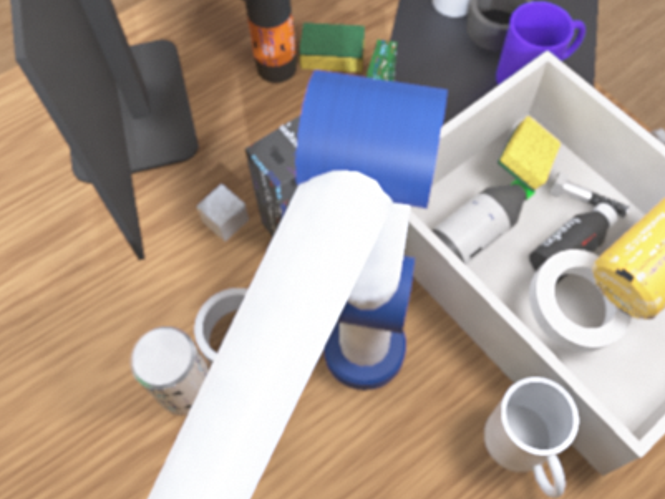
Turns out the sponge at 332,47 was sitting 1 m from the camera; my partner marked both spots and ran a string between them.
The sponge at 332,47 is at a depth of 1 m.
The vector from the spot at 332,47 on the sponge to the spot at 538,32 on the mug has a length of 0.283 m.
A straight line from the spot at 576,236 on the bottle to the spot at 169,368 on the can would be 0.479 m long.
